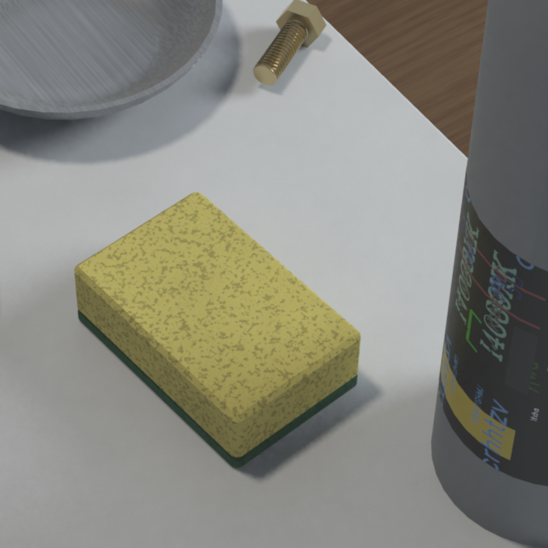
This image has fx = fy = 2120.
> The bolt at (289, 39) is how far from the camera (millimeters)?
948
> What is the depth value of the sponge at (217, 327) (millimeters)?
817
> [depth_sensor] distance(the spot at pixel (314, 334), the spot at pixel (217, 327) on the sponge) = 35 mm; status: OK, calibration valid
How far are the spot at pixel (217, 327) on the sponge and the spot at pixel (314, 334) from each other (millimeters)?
35
